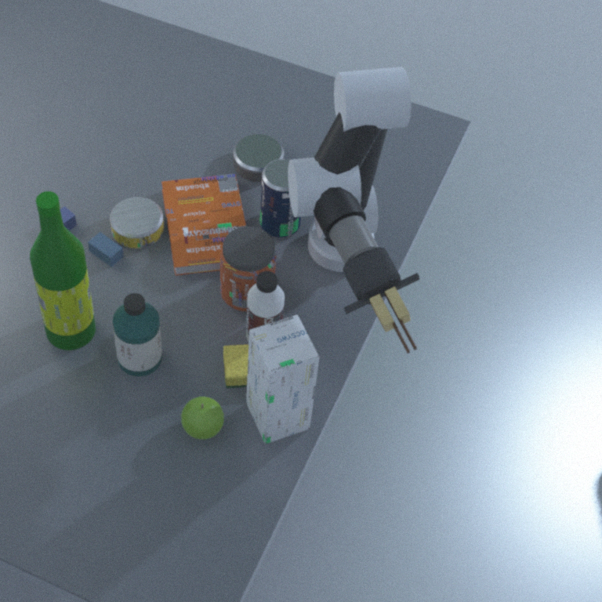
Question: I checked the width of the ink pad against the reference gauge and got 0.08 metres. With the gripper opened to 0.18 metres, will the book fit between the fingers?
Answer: yes

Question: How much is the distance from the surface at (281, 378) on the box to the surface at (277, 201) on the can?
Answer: about 0.38 metres

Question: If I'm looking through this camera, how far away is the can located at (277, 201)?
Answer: about 1.77 metres

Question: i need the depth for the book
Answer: about 1.84 metres

